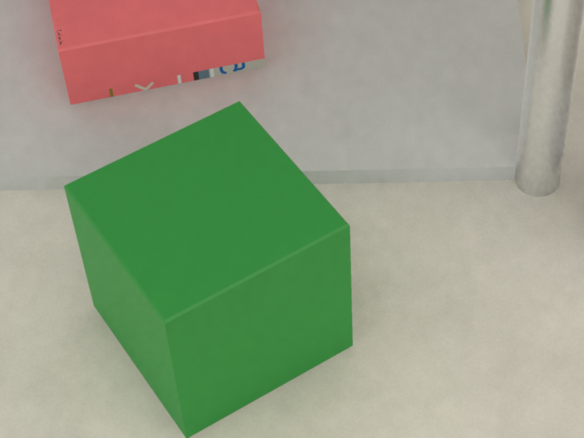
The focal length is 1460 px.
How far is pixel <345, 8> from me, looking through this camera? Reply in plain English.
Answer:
Pixel <345, 8> is at a depth of 57.3 centimeters.
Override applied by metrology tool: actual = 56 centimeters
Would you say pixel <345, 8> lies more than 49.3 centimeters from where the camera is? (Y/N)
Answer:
Y
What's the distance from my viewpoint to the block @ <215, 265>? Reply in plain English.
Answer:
The distance between the lens and the block @ <215, 265> is 41.3 centimeters.
